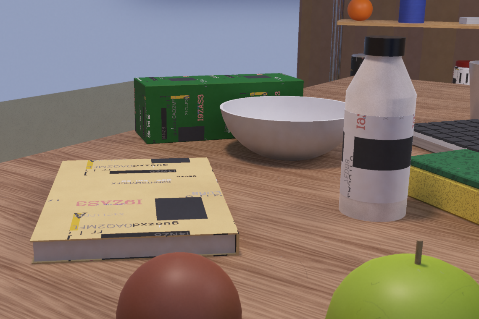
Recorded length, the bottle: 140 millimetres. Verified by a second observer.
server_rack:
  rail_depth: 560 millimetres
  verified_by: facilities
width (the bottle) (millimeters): 51
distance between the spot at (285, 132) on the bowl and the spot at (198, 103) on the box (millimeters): 149
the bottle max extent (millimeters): 140
